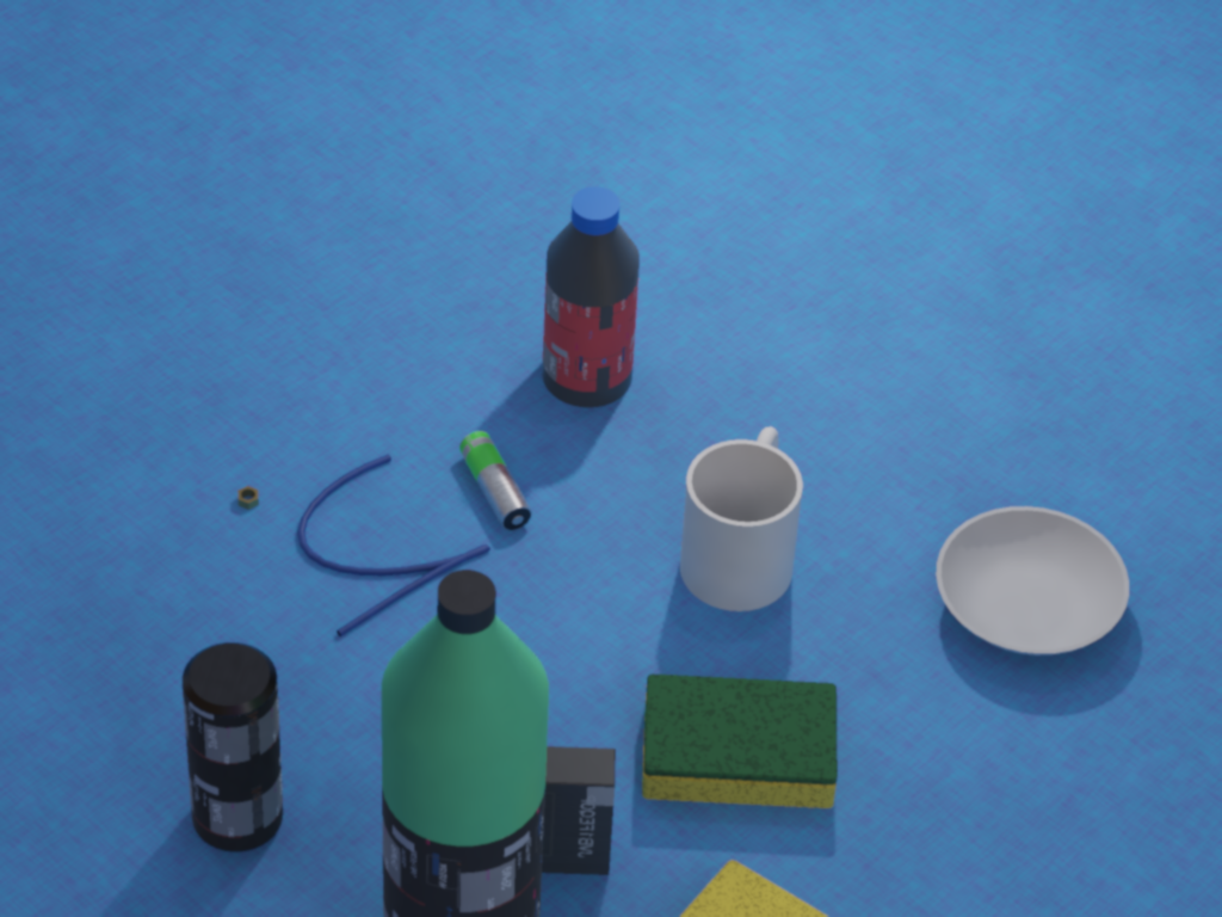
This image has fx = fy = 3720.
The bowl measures 0.12 m across.
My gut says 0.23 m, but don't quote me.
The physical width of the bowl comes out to 0.12 m.
